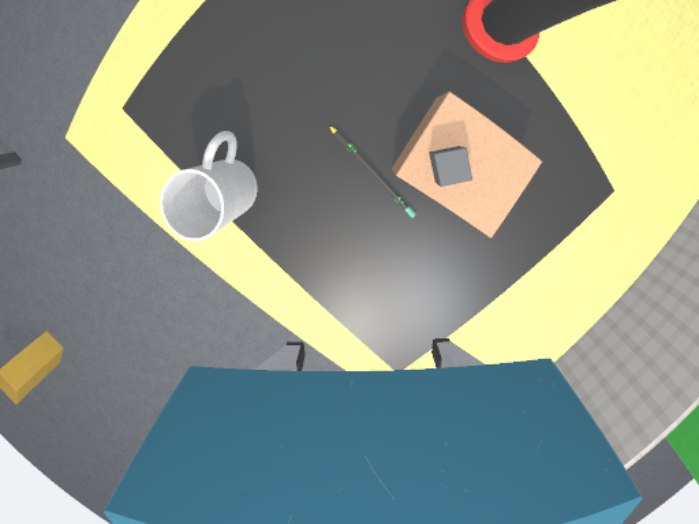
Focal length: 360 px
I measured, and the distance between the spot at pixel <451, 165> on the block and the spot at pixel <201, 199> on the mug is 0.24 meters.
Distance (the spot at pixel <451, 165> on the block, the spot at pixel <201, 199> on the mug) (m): 0.24
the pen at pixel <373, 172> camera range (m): 0.33
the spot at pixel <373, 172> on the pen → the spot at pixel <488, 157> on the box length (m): 0.11
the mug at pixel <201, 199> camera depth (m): 0.34
